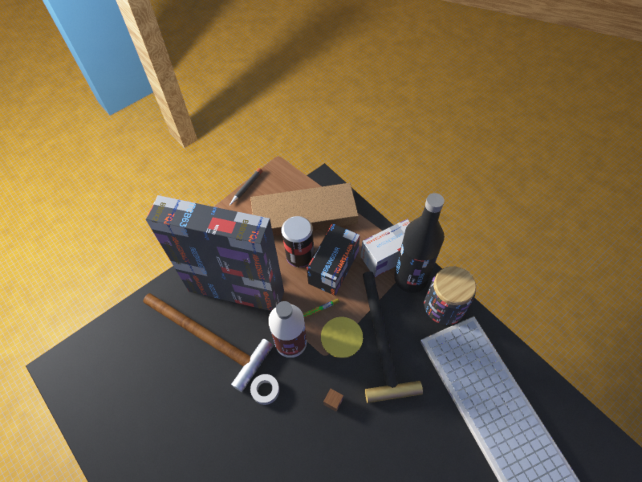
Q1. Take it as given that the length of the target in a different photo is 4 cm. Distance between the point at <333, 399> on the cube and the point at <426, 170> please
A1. 161.2 cm.

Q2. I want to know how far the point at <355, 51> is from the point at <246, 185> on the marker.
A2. 187 cm.

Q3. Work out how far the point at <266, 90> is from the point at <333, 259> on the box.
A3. 184.5 cm.

